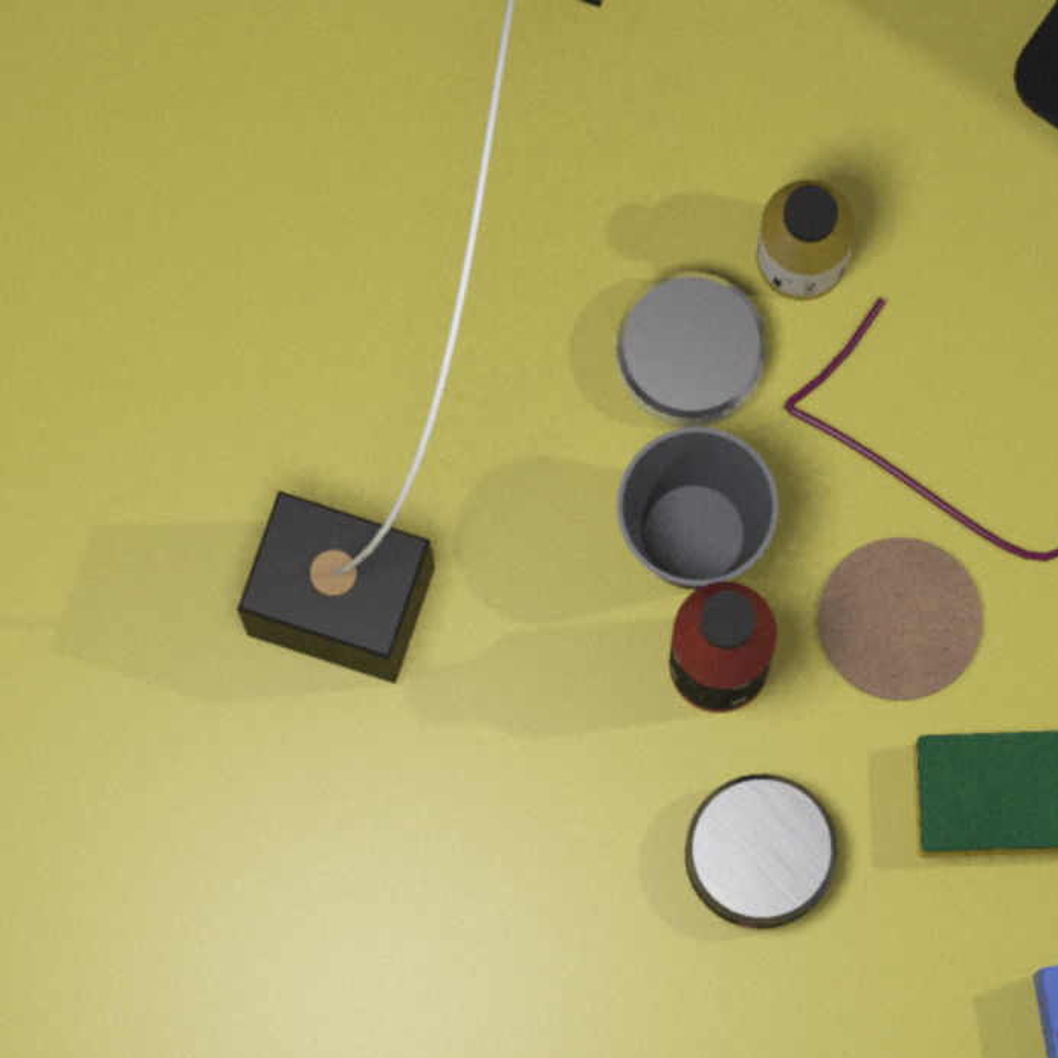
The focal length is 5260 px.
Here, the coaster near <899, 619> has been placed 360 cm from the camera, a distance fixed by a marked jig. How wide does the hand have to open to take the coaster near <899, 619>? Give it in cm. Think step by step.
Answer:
Distance from the camera: about 360.0 cm (your figure)
Endpoints: (819, 619), (982, 619)
Size in the image = 982 - 819 = 163 px
Actual size = distance from the camera * size in the image / focal length = 360.0 * 163 / 5260 = 11.2 cm
